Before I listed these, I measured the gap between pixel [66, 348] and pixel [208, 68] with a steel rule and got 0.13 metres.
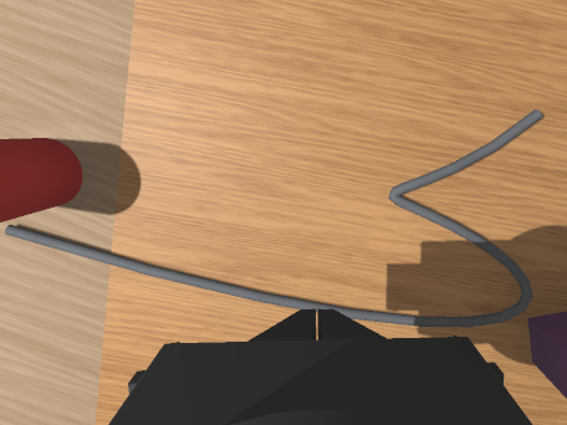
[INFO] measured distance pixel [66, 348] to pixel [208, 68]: 0.13 metres
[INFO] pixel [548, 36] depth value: 0.137 metres
